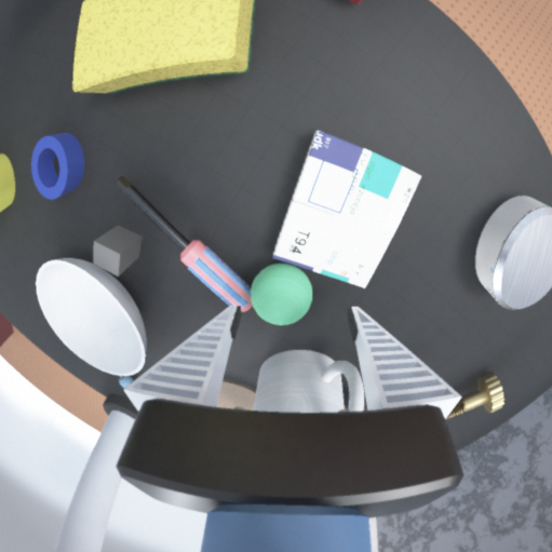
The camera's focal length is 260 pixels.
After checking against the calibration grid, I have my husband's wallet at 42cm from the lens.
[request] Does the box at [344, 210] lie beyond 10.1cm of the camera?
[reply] Yes.
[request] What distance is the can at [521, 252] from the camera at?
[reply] ~11.8cm.
